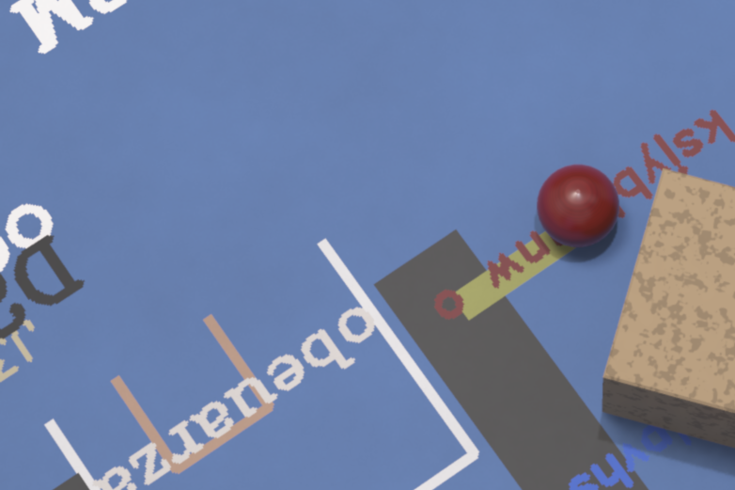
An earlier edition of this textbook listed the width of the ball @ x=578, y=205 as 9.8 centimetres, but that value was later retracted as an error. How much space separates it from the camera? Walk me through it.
Actual span ≈ 2.7 cm
Opposite edges: (537, 205), (618, 205)
Apparent span = 618 - 537 = 81 px
Focal length ≈ 2450 px
Depth = focal length × actual span / apparent span = 2450 × 2.7 / 81 = 81.7 cm
